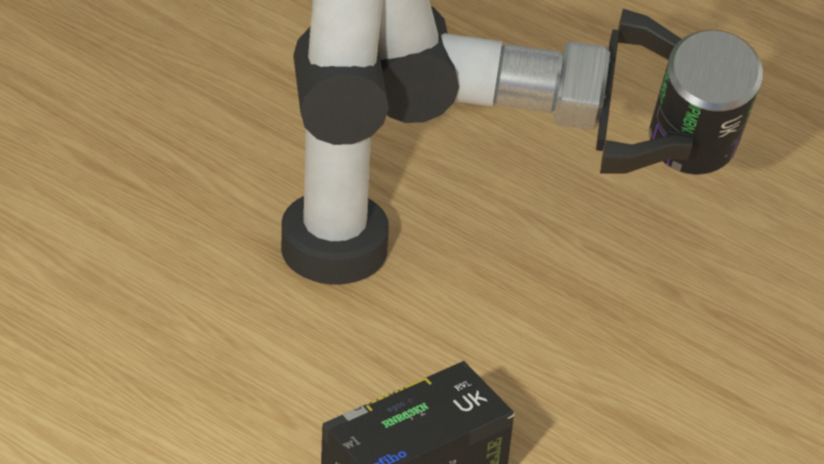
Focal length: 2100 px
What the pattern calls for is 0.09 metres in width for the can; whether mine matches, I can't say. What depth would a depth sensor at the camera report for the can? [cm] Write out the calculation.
Physical size ≈ 7.1 cm
Edge pixels: (660, 89), (749, 115)
Apparent size = √((749 - 660)² + (115 - 89)²) = 93 px
Distance from the camera = focal length · physical size / apparent size = 2100 · 7.1 / 93 = 160.3 cm
